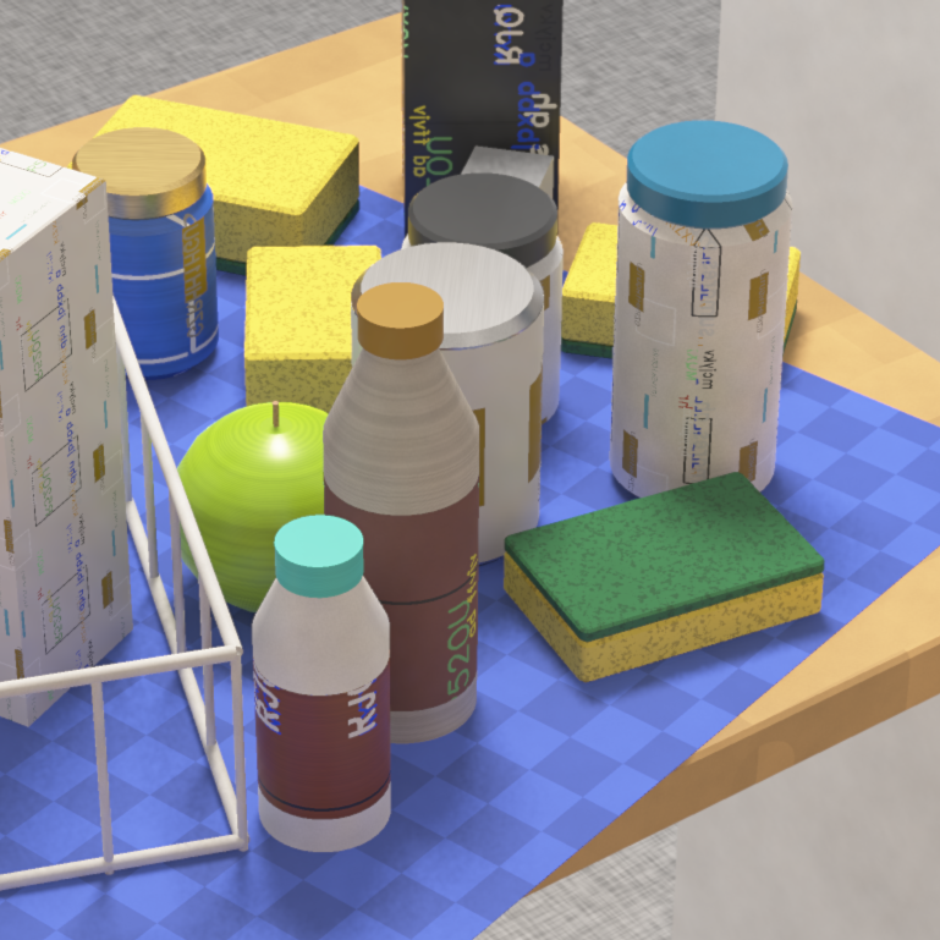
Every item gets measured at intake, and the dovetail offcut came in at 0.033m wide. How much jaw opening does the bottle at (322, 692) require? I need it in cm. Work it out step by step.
Depth ≈ 121.3 cm
Edge pixels: (255, 684), (389, 683)
Apparent size = √((389 − 255)² + (684 − 683)²) = 134 px
Focal length ≈ 3520 px
Physical size = depth × apparent size ÷ focal length = 121.3 × 134 ÷ 3520 = 4.6 cm
